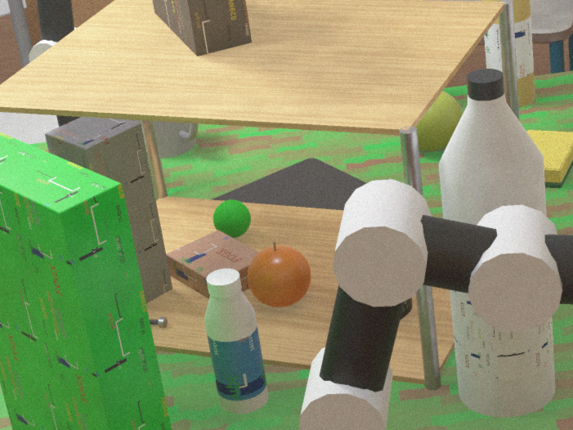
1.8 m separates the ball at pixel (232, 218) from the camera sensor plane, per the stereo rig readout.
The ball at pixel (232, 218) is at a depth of 1.8 m.
